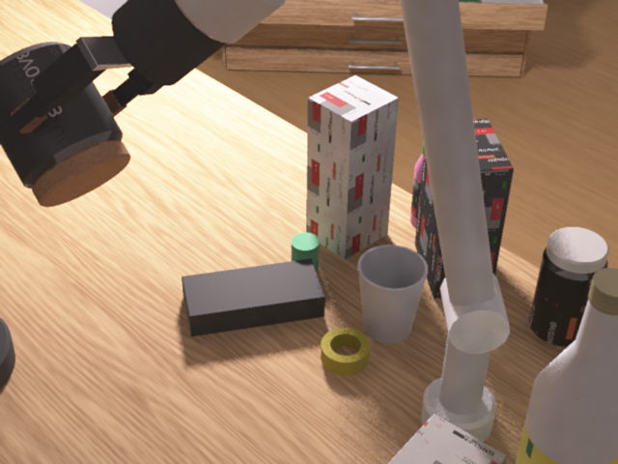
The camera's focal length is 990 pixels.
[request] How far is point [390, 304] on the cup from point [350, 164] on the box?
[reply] Around 6.5 inches.
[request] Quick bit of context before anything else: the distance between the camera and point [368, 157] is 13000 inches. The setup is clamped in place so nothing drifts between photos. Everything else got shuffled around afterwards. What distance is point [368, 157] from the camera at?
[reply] That 13000 inches doesn't fit this picture. I'd estimate 42.7 inches.
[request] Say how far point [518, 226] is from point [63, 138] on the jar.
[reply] About 70.1 inches, straight-line.
